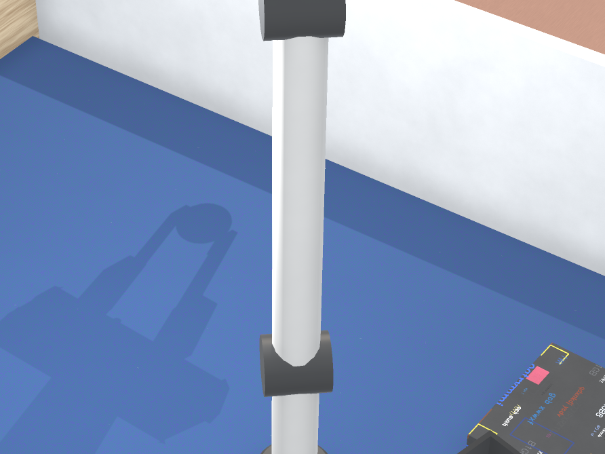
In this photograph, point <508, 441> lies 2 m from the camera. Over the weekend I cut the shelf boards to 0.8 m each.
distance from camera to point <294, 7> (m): 1.5
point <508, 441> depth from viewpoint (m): 2
